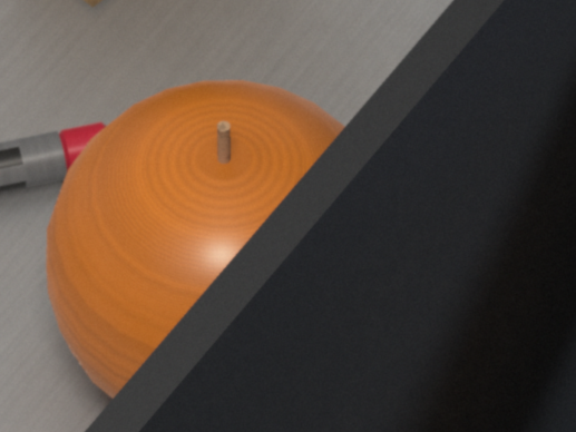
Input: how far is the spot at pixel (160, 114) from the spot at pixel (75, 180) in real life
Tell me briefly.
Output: About 2.1 cm apart.
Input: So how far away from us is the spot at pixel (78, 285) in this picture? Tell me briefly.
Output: 90.9 cm.
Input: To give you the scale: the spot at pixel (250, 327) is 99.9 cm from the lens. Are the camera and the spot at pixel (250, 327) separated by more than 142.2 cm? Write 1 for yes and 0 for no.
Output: 0
